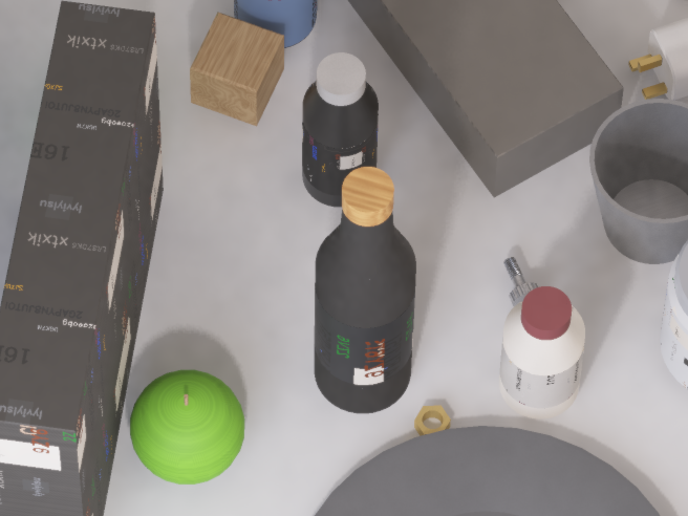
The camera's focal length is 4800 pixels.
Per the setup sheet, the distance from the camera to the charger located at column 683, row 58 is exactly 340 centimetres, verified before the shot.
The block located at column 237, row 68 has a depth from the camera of 338 centimetres.
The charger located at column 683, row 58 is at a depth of 340 centimetres.
